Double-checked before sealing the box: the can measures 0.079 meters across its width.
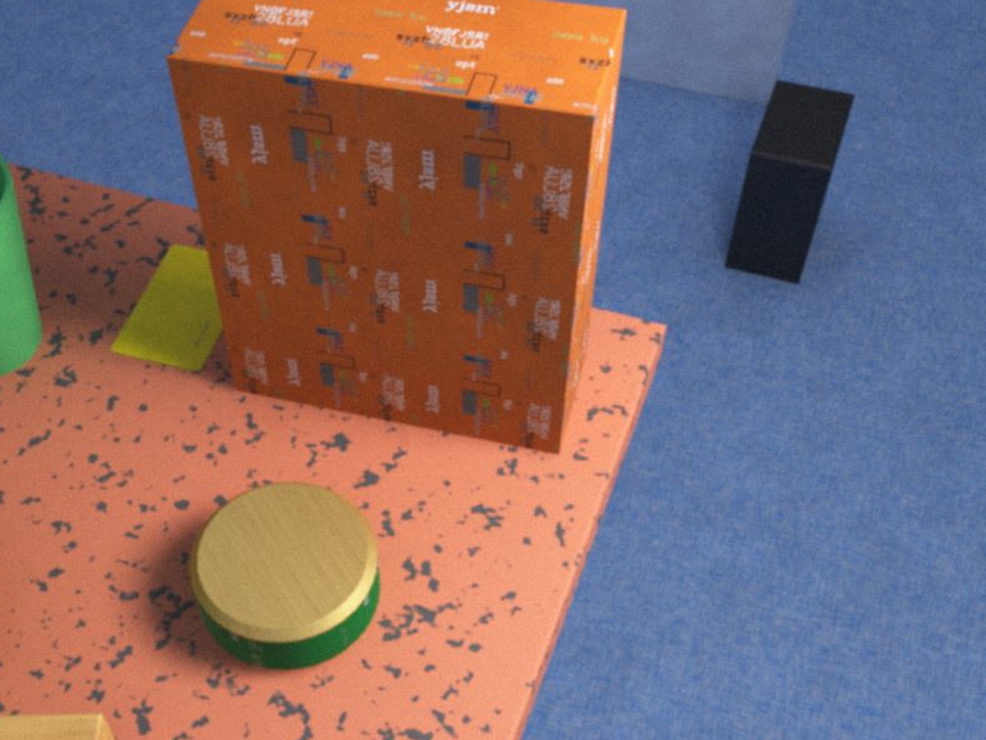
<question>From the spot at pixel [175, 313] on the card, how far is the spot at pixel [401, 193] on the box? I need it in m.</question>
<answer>About 0.207 m.</answer>
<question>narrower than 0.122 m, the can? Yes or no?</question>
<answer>Yes.</answer>
